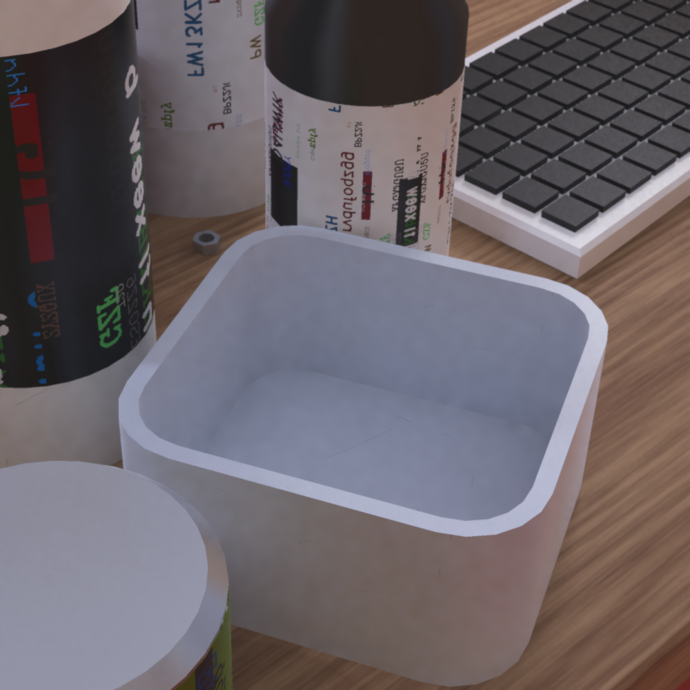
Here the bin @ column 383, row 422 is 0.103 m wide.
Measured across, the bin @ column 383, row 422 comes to 0.103 m.
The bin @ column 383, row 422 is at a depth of 0.357 m.
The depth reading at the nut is 0.412 m.
